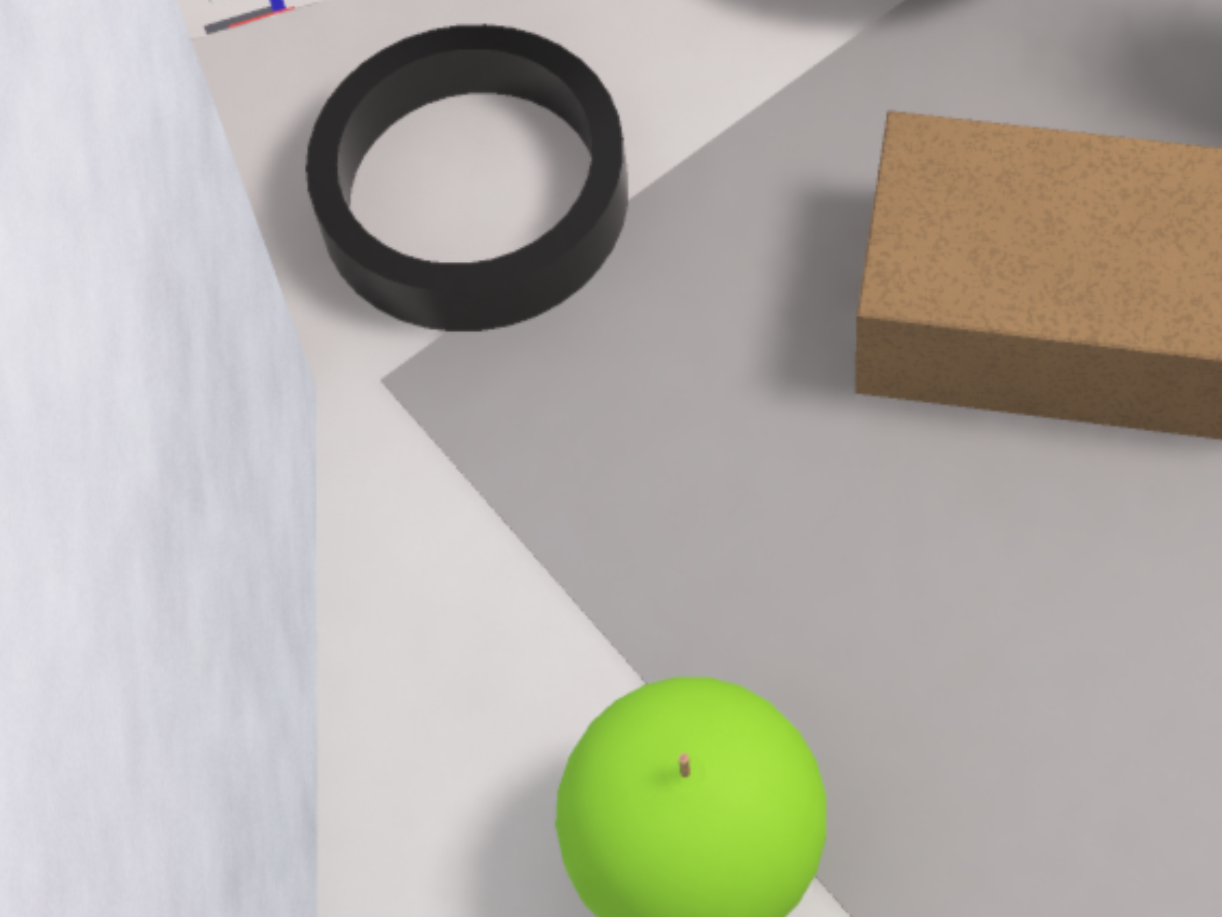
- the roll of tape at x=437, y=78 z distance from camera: 30.8 inches
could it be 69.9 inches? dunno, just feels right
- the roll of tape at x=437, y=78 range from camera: 30.8 inches
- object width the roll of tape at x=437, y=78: 3.6 inches
